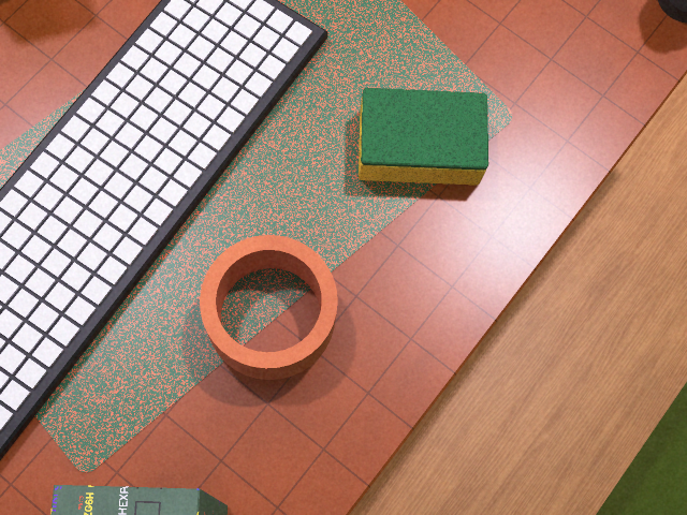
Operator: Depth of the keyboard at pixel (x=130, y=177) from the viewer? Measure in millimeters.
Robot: It's roughly 745 mm from the lens.
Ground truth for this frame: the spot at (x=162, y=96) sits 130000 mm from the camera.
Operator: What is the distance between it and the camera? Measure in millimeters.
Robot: Roughly 763 mm. The 130000 mm figure must have the wrong number or unit.
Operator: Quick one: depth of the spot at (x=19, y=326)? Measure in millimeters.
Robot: 707 mm from the camera.
